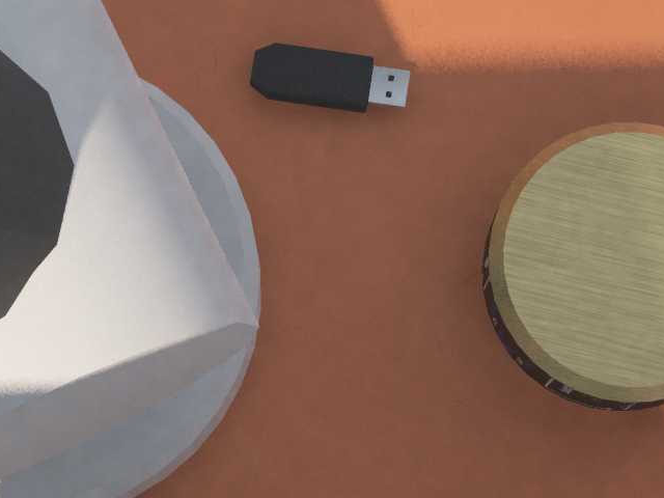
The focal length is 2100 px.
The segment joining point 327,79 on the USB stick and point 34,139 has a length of 214 mm.
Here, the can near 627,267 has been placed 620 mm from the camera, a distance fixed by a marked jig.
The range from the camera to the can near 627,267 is 620 mm.
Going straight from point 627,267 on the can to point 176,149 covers 138 mm.
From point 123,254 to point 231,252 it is 148 mm.
